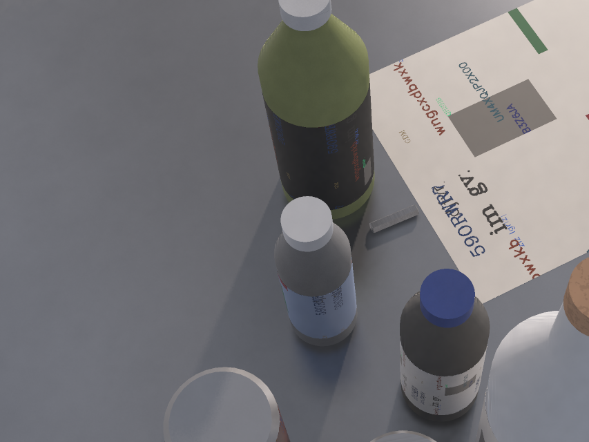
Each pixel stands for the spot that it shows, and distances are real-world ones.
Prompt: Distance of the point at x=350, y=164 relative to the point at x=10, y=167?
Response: 28 centimeters

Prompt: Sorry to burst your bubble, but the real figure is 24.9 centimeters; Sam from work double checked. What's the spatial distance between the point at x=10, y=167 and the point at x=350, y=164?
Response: 24.9 centimeters

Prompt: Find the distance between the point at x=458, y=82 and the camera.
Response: 74.1 centimeters

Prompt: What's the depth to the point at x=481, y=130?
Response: 72.2 centimeters

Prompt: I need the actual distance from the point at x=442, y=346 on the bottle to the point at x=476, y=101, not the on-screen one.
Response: 24.7 centimeters

